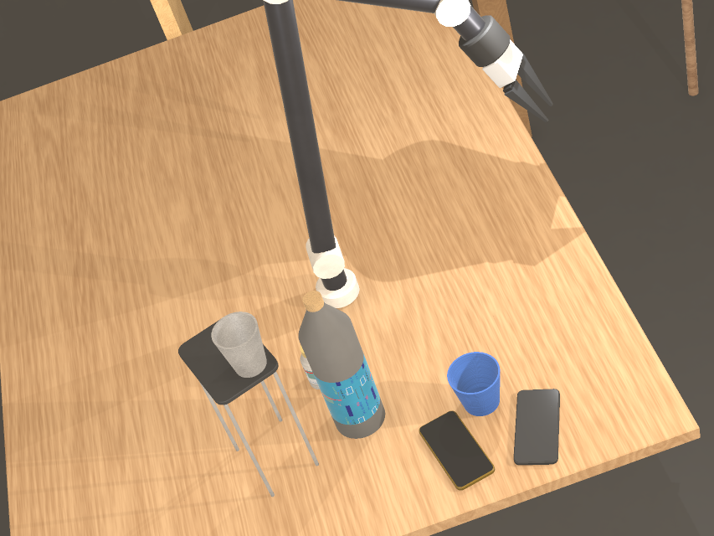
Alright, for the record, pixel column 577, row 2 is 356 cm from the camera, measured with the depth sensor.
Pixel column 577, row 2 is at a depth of 356 cm.
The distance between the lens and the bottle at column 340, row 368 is 178 cm.
